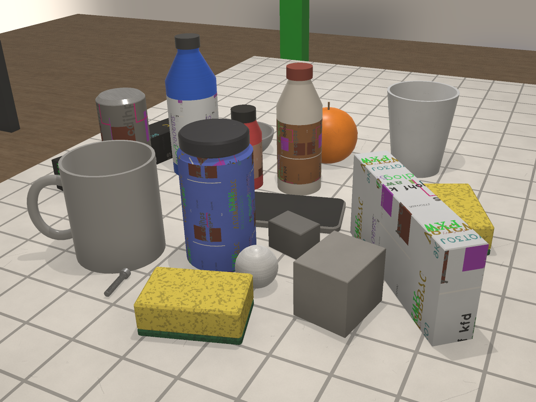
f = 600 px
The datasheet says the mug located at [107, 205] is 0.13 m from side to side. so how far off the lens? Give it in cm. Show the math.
True size: about 13.0 cm (as stated)
Edges: (29, 216), (160, 201)
Size in pixels = sqrt((160 - 29)^2 + (216 - 201)^2) = 132 px
Distance from the camera = focal length * true size / size in pixels = 600 * 13.0 / 132 = 59.1 cm
